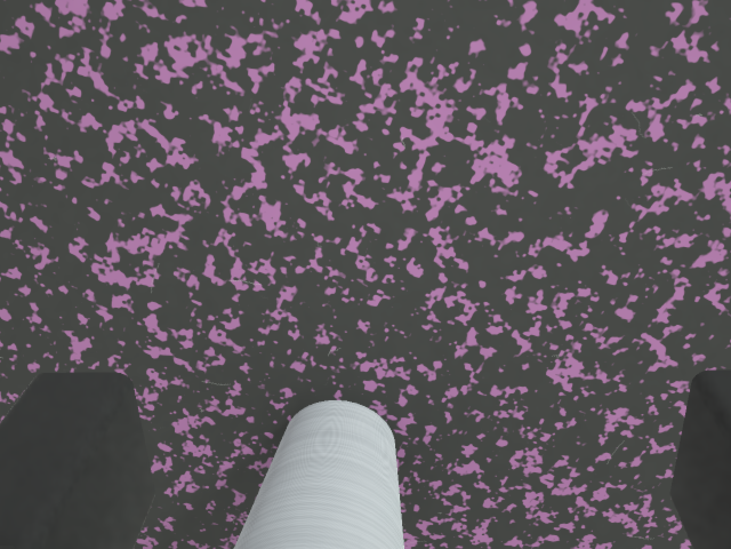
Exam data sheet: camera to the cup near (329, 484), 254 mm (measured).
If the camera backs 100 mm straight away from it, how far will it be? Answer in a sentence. It works out to 354 mm.
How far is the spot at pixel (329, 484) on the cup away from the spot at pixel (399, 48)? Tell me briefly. Straight line: 142 mm.
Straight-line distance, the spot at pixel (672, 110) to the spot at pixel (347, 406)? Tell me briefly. 158 mm
